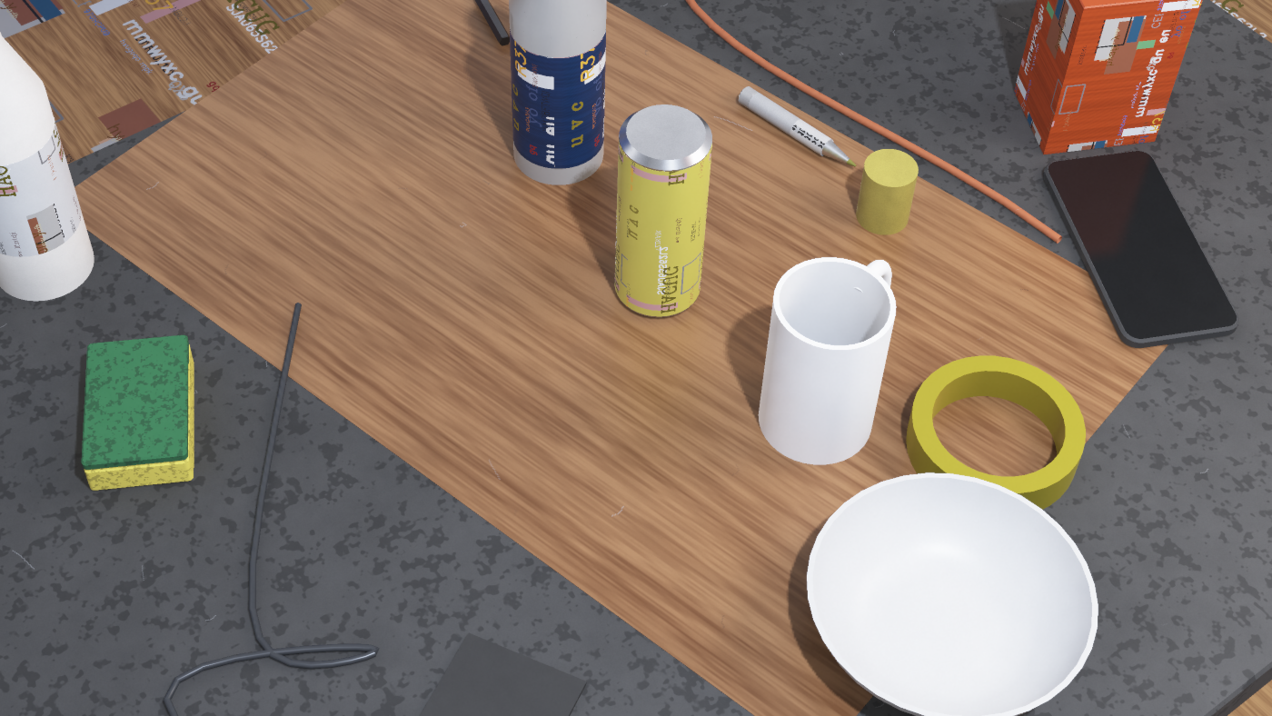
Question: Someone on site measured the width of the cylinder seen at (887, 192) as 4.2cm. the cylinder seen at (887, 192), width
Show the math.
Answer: True span ≈ 4.2 cm (from the question)
Answer: 4.2 cm
